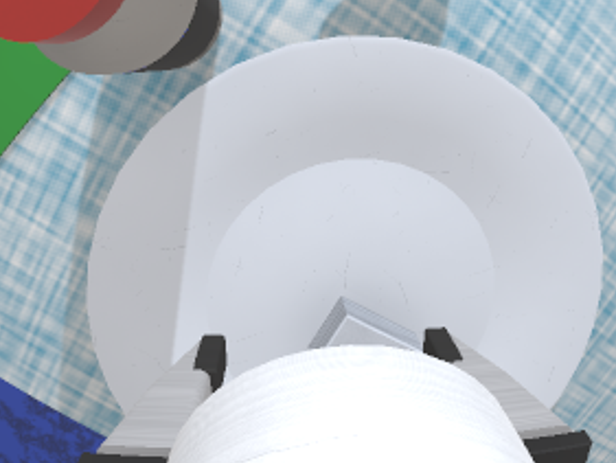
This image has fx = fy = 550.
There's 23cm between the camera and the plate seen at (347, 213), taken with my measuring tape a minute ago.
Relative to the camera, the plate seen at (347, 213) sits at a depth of 23cm.
